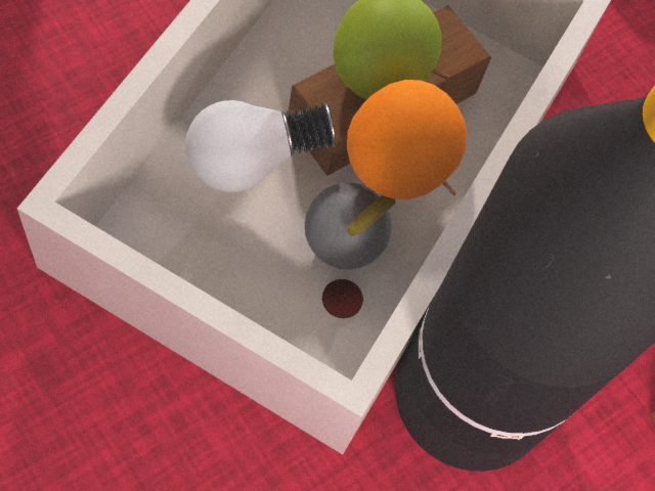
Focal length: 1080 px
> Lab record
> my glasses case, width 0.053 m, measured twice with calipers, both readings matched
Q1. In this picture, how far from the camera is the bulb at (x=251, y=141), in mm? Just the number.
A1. 576

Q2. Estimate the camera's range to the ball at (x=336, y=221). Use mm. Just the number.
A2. 587

